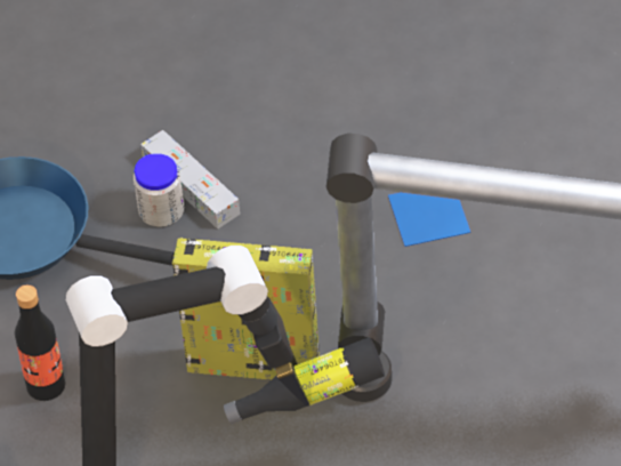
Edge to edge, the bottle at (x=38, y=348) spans 0.06 meters.
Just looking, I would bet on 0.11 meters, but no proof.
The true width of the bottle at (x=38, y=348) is 0.06 meters.
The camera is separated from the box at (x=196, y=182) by 4.21 meters.
